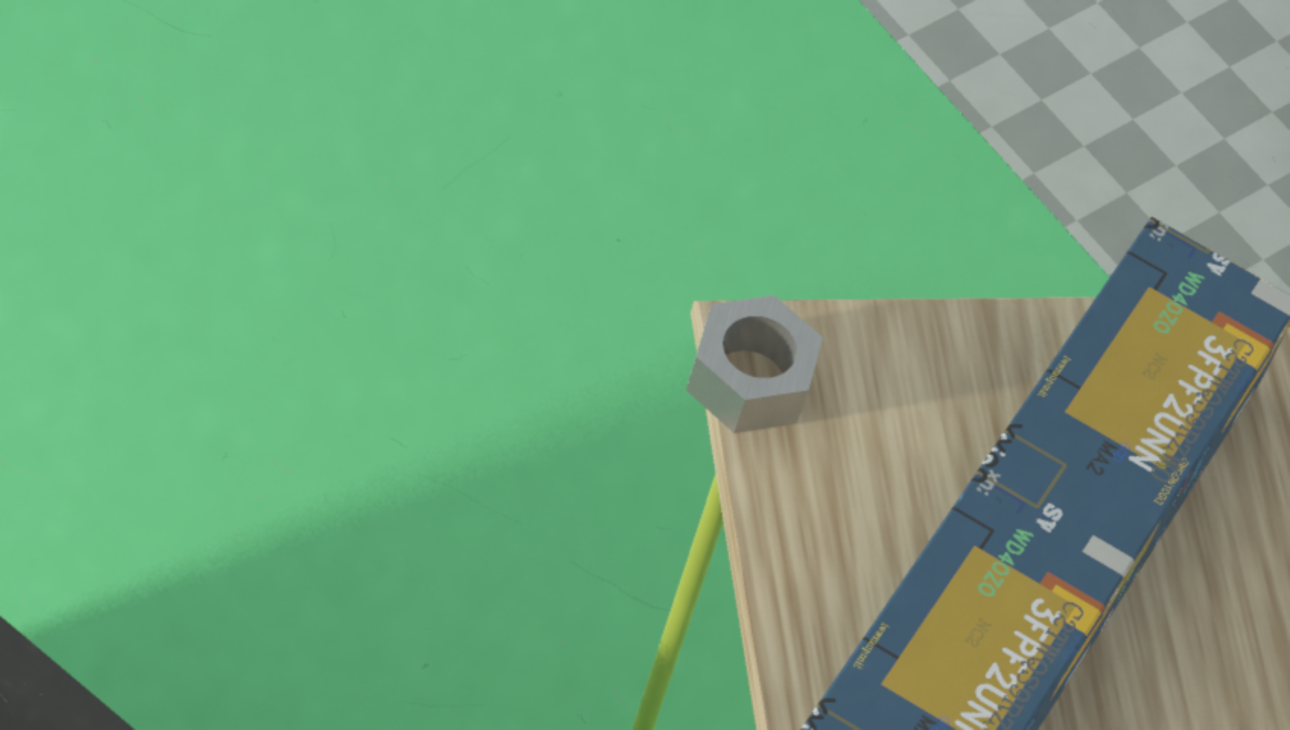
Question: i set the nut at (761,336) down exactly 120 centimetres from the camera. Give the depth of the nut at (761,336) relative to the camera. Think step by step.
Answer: Distance = 120.0 cm (from the question)
So the depth is 120.0 cm.
